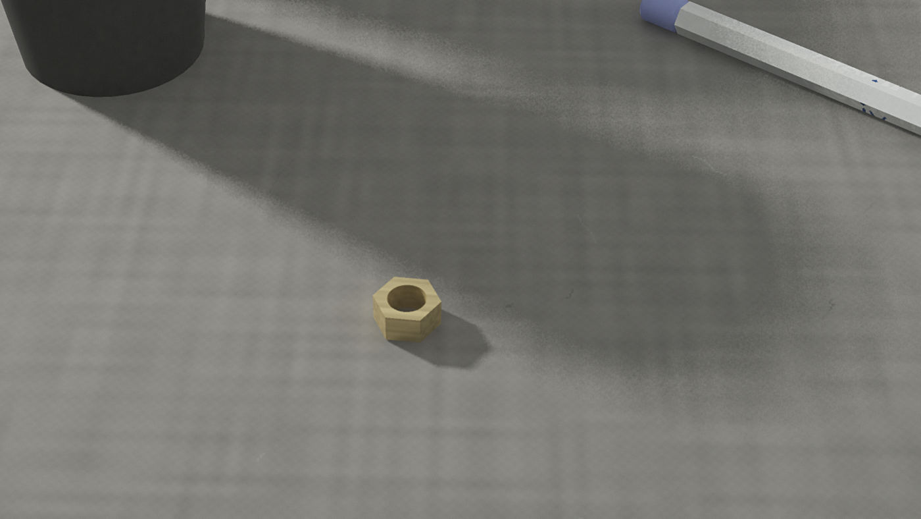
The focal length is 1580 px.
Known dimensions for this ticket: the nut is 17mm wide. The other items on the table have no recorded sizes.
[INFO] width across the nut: 17mm
